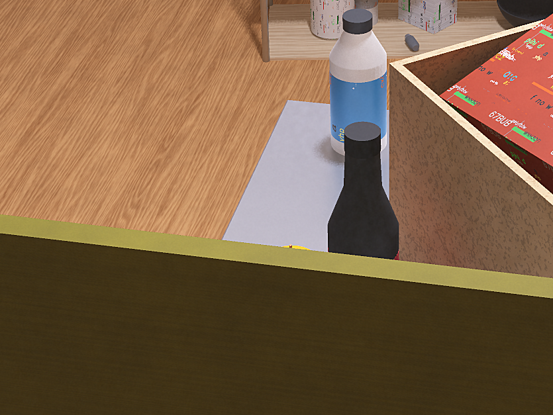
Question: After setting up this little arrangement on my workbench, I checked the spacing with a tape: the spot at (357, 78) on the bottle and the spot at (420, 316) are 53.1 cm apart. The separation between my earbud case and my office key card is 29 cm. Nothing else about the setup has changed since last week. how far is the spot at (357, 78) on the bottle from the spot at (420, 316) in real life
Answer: 53.1 cm

